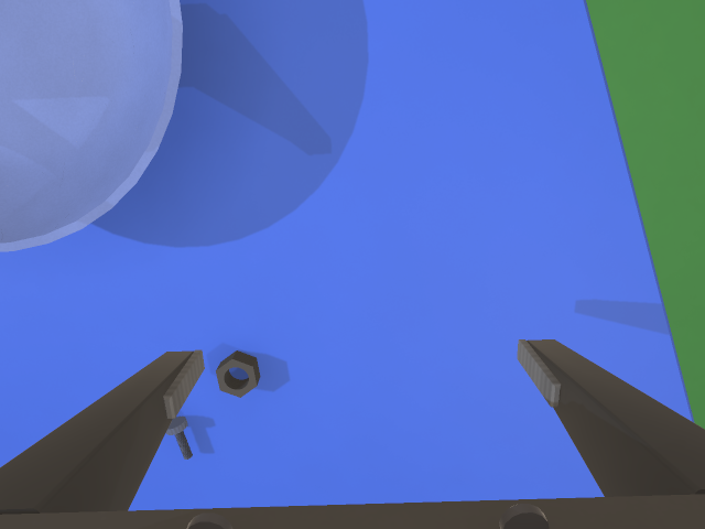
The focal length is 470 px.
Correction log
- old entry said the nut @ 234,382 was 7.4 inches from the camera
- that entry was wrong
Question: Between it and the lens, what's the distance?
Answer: about 8 inches

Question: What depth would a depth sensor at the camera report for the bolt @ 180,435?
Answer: about 8.2 inches

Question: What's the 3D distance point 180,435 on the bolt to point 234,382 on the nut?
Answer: about 1.4 inches

